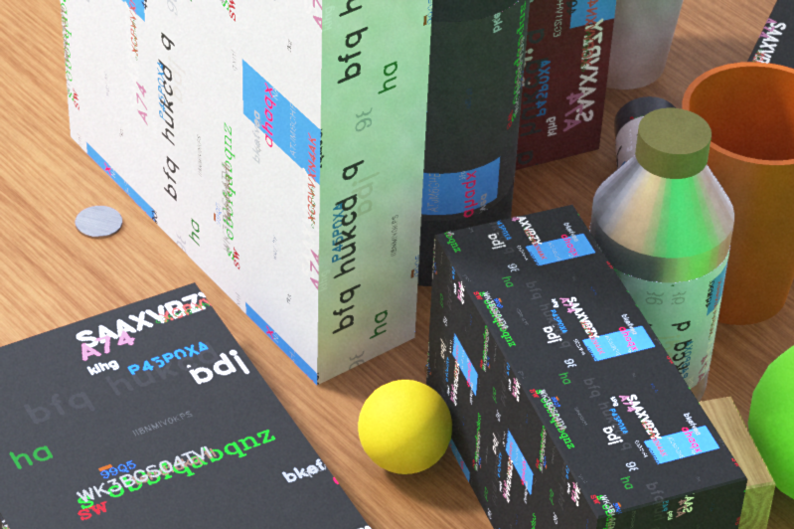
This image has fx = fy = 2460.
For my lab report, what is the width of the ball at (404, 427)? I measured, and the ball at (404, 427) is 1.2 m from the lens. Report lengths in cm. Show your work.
Depth ~ 120.0 cm, as given
Opposite edges: (359, 427), (451, 427)
Size in the image = 451 - 359 = 92 px
Actual size = depth * size in the image / focal length = 120.0 * 92 / 2460 = 4.5 cm
